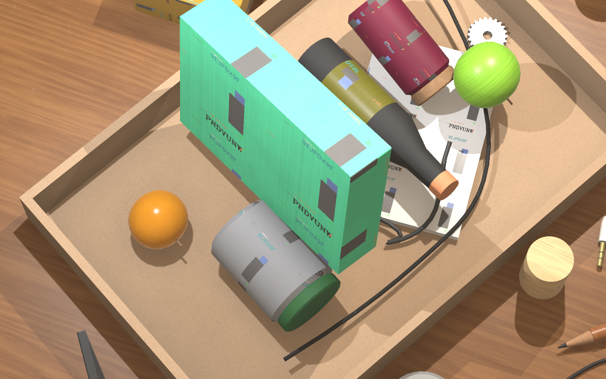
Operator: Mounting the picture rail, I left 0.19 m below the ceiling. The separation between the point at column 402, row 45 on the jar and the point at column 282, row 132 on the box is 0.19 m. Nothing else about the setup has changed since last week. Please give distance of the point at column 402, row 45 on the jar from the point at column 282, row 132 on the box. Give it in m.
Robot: 0.19 m
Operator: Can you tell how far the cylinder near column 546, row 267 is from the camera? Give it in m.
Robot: approximately 1.59 m
